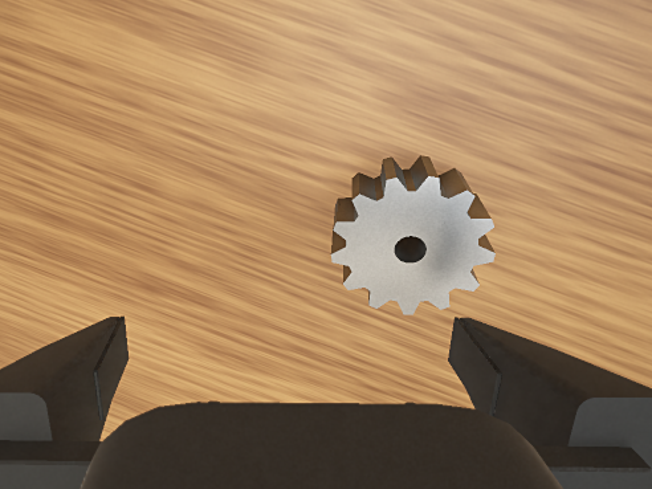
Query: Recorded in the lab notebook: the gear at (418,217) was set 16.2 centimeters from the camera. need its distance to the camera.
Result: In camera coordinates, the gear at (418,217) has a depth of 16.2 centimeters.
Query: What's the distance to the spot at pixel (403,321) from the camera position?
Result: In camera coordinates, the spot at pixel (403,321) has a depth of 20.6 centimeters.
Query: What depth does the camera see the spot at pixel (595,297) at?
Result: In camera coordinates, the spot at pixel (595,297) has a depth of 19.7 centimeters.
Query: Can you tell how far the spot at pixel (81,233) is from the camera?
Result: The distance from the camera to the spot at pixel (81,233) is 19.4 centimeters.
